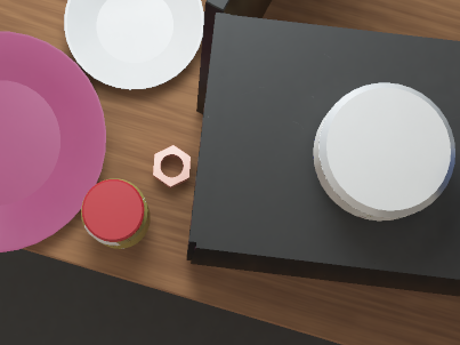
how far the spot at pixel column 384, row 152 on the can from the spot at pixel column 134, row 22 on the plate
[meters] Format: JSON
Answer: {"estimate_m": 0.52}
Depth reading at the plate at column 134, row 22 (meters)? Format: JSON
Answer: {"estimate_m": 1.06}
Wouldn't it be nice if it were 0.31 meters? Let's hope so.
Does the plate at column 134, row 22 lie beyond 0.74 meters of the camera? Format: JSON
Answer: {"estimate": true}
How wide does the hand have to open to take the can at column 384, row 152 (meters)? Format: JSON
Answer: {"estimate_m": 0.09}
